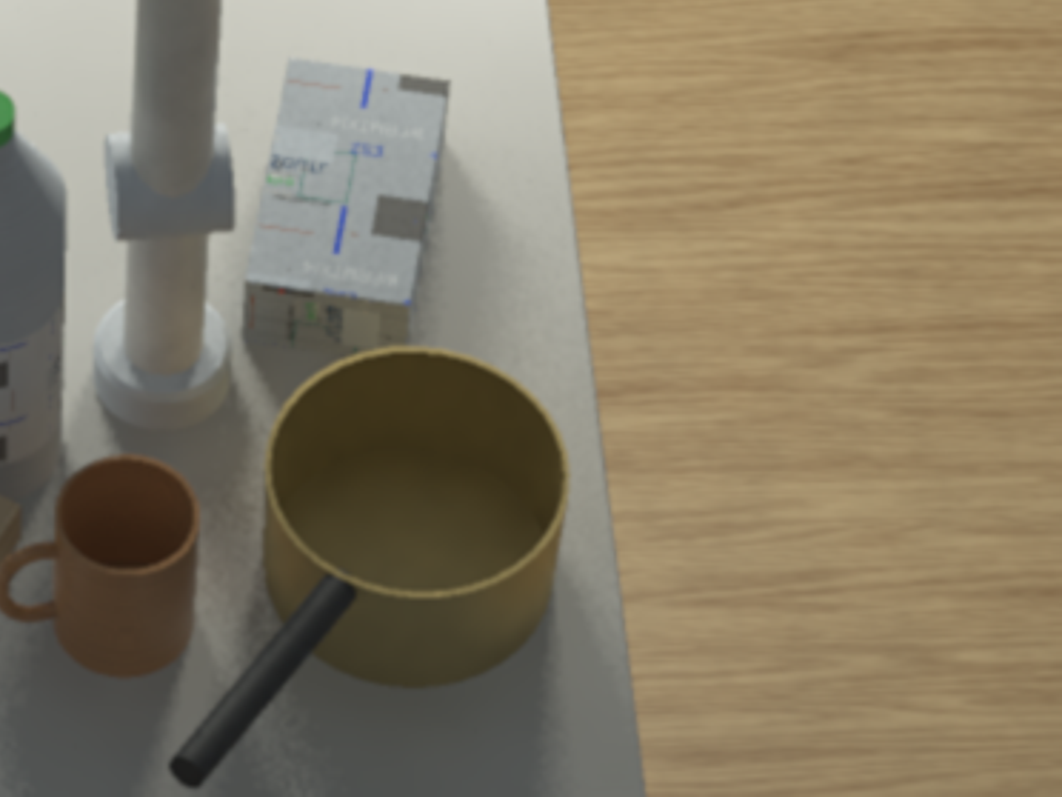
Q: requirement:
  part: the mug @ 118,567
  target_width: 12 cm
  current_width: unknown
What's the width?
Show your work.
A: Distance ≈ 381.9 cm
Edge pixels: (54, 519), (193, 610)
Span in pixels = √((193 - 54)² + (610 - 519)²) = 166 px
Focal length ≈ 6850 px
Physical span = distance · span in pixels / focal length = 381.9 · 166 / 6850 = 9.3 cm
